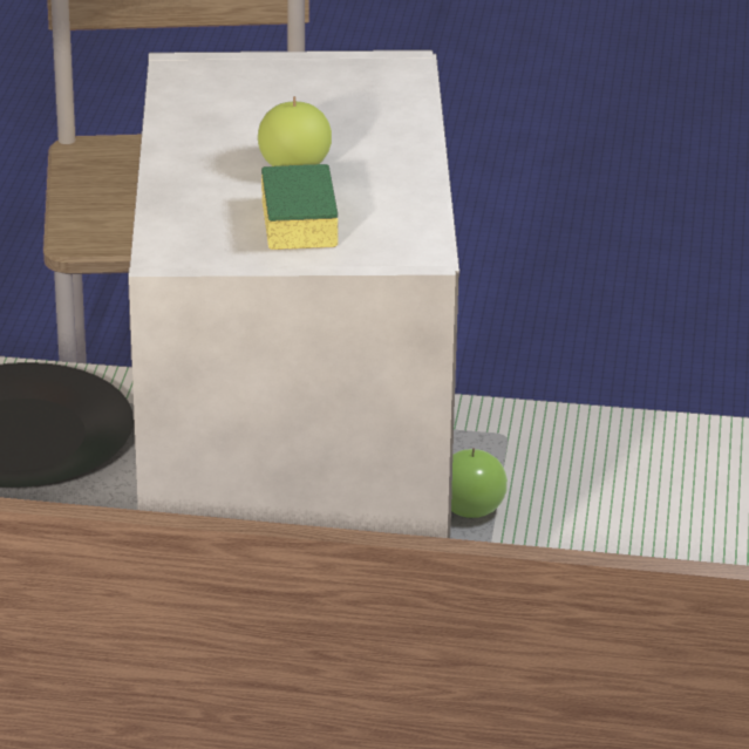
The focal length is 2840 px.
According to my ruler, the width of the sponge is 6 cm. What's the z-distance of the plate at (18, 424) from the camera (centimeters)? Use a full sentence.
Seen from the camera, the plate at (18, 424) lies at a depth of 283 cm.
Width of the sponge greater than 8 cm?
no
